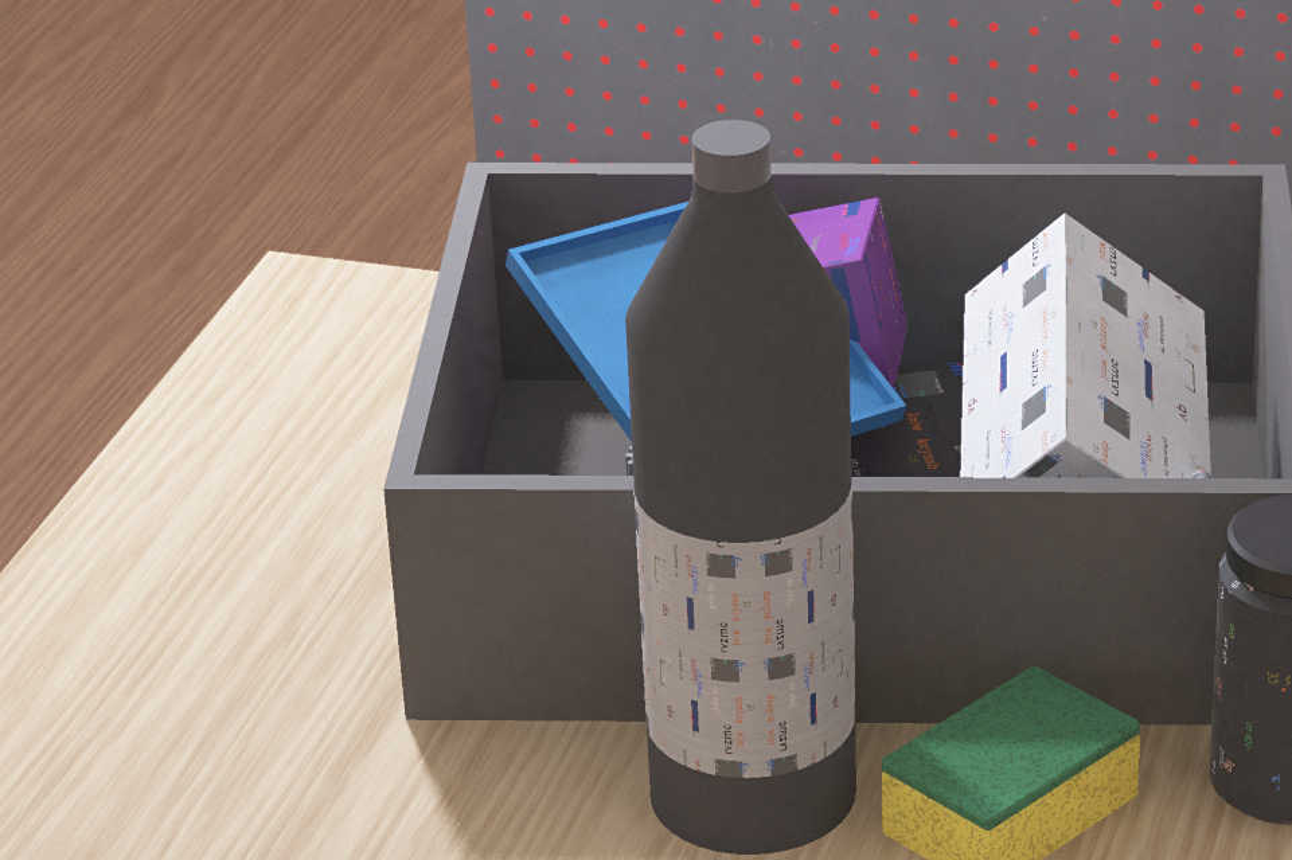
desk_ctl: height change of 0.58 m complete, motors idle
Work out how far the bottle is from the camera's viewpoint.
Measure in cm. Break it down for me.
Actual size ~ 8.7 cm
Edge pixels: (633, 488), (851, 485)
Size in pixels = sqrt((851 - 633)**2 + (488 - 485)**2) = 218 px
Focal length ~ 3690 px
Distance from the camera = focal length * actual size / size in pixels = 3690 * 8.7 / 218 = 147.3 cm
